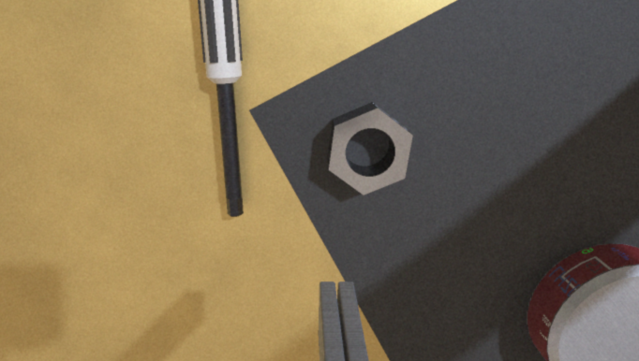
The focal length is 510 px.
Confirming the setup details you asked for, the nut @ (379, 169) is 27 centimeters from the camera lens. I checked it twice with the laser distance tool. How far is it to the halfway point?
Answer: 13.5 centimeters.
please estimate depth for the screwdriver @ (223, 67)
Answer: 24.8 centimeters.
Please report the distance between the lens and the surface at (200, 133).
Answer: 27.6 centimeters.
